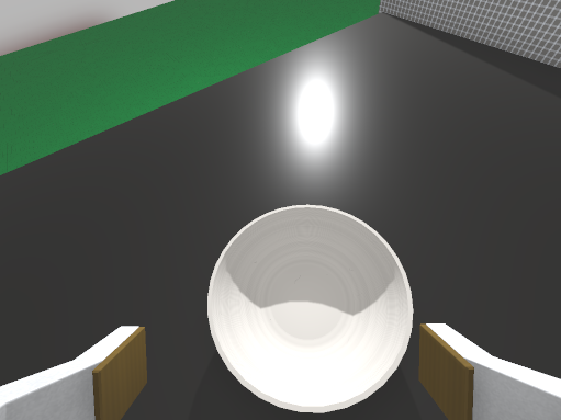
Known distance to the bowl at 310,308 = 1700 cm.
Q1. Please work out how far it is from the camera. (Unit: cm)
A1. About 21.7 cm, going by the photo. Is 1700 cm a typo?

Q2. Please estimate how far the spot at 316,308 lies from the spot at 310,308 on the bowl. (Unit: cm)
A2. Roughly 0.6 cm.

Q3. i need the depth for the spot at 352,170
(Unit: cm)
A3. It's roughly 30.7 cm from the lens.

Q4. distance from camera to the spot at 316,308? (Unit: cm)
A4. About 21.7 cm.

